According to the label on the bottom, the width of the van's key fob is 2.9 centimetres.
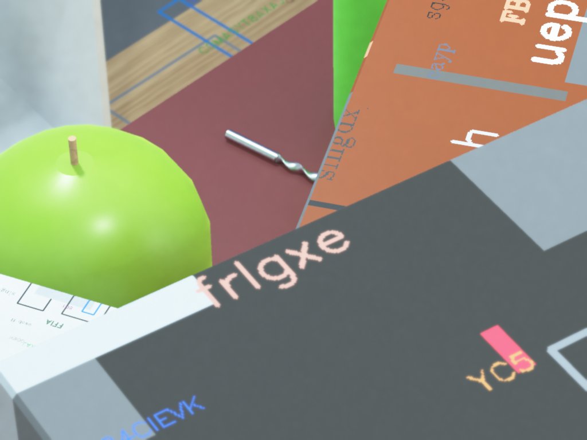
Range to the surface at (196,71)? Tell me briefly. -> Approximately 202.4 centimetres.
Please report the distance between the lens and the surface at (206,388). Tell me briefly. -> 34.5 centimetres, roughly.
